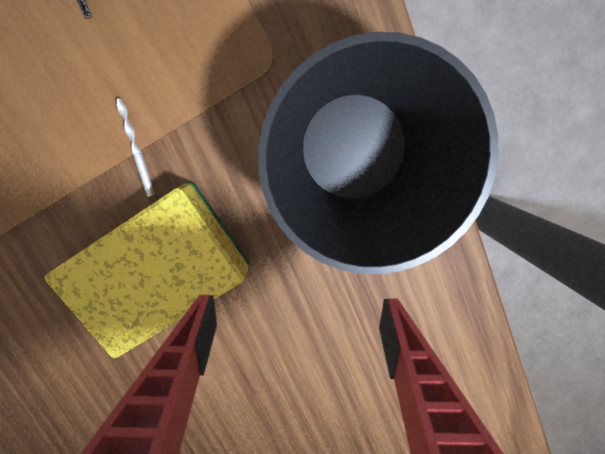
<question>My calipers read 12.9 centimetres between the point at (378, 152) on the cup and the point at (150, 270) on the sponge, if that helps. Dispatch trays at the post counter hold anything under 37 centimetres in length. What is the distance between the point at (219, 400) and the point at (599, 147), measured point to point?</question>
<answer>108 centimetres</answer>
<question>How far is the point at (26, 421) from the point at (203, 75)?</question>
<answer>24.2 centimetres</answer>
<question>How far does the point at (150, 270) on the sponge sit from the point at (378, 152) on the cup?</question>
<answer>12.9 centimetres</answer>
